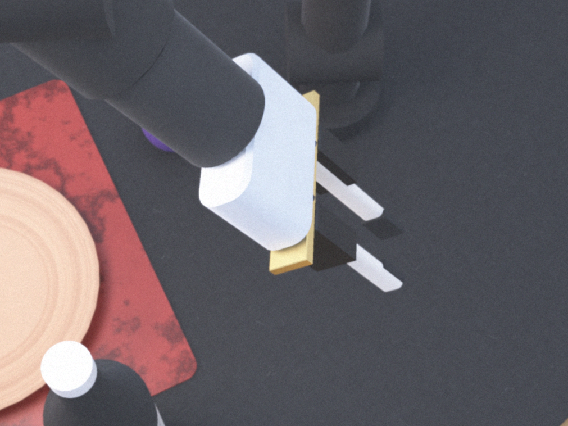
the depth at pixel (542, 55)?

41.3 inches

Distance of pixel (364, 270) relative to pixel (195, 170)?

17.4 inches

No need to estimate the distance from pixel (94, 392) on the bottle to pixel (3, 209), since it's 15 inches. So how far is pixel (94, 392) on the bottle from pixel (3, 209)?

15 inches

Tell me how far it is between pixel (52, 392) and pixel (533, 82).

23.3 inches

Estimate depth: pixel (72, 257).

36.4 inches

